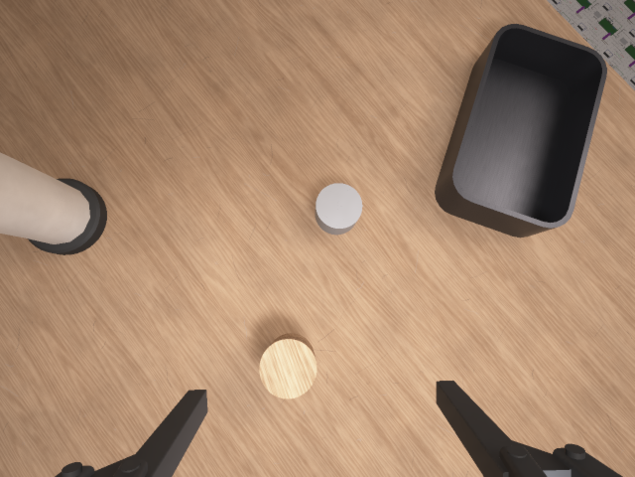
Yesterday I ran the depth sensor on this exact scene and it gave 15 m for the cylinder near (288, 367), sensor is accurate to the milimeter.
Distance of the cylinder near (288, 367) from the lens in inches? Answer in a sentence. About 15 in, going by the photo. Is 15 m a typo?
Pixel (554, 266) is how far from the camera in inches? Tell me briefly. Approximately 19.4 in.
